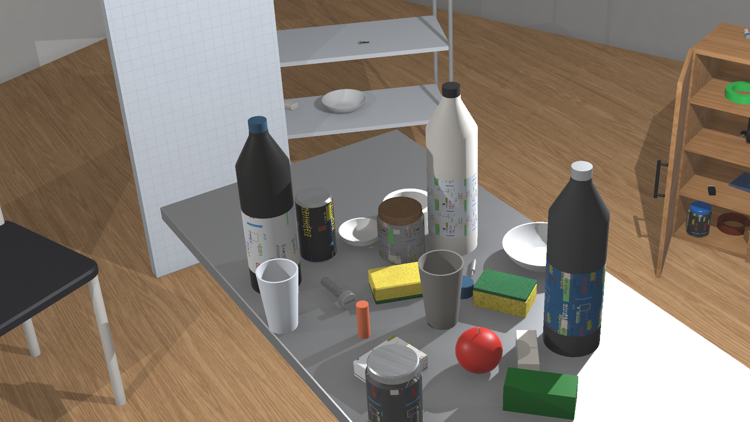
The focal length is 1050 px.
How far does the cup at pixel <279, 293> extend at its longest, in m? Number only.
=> 0.12
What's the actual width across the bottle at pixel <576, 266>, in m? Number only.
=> 0.09
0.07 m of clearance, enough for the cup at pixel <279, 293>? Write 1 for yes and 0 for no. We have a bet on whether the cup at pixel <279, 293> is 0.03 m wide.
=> 1
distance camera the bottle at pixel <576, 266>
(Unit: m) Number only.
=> 1.53
